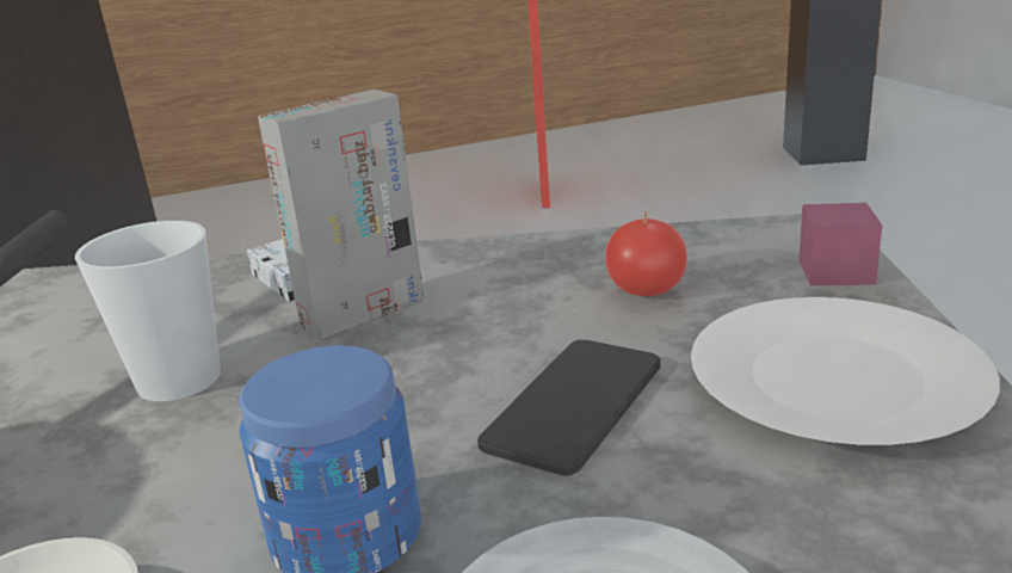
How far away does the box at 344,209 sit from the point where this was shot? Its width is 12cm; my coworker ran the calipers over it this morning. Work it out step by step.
True size ≈ 12.0 cm (from the question)
Edges: (280, 228), (411, 201)
Size in the image = √((411 − 280)² + (228 − 201)²) = 134 px
Focal length ≈ 880 px
Distance = focal length × true size / size in the image = 880 × 12.0 / 134 = 78.8 cm
